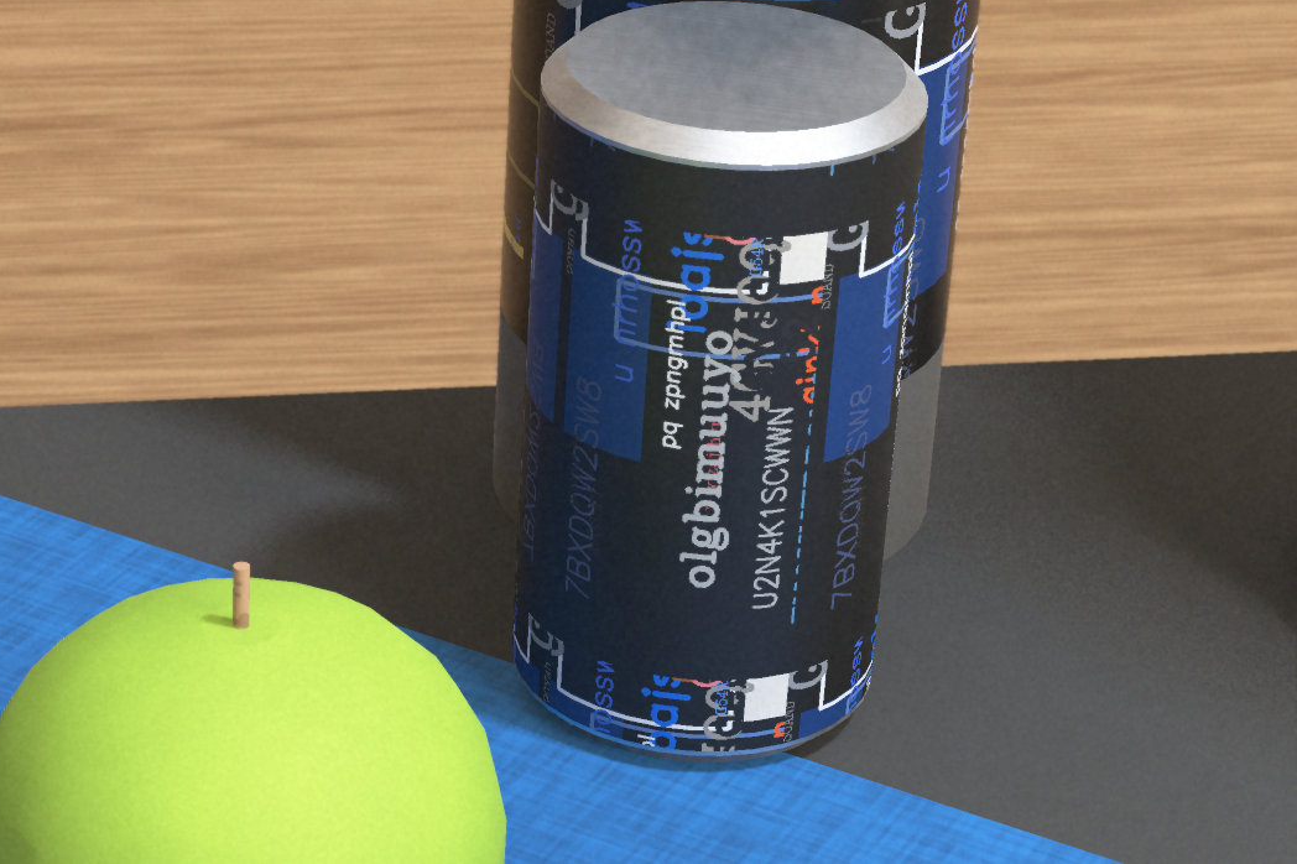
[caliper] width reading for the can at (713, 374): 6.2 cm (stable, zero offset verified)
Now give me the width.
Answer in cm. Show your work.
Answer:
Actual size ≈ 6.2 cm (as stated)
There's nothing to calculate: the width is 6.2 cm.
